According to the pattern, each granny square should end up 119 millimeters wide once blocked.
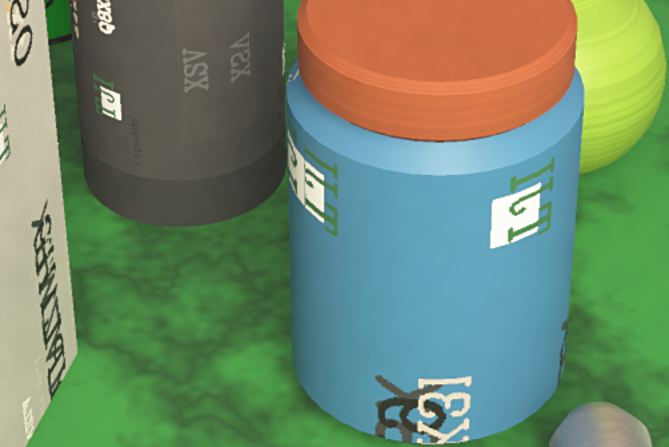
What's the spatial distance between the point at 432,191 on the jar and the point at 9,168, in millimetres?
90

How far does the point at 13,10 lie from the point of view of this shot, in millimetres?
452

